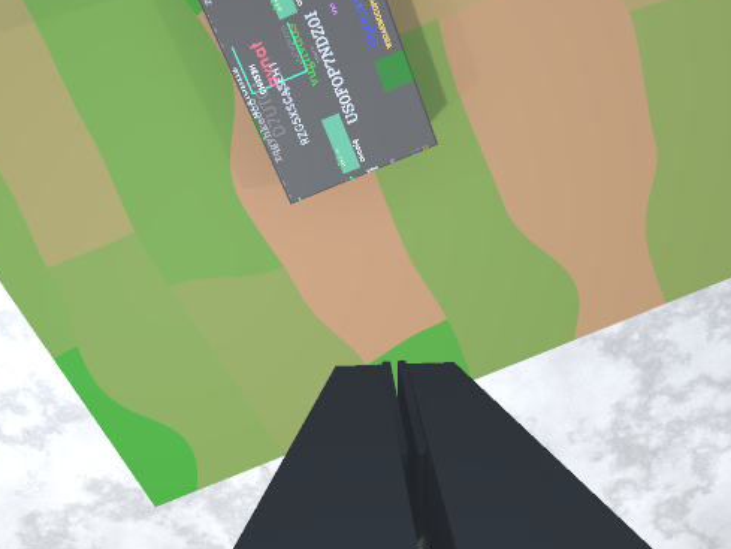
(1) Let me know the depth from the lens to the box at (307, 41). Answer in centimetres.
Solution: Roughly 27.1 centimeters.
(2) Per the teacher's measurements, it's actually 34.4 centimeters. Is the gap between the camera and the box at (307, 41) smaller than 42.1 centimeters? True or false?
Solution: True.
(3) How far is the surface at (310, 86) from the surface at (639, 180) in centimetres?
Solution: Roughly 20.7 centimeters.
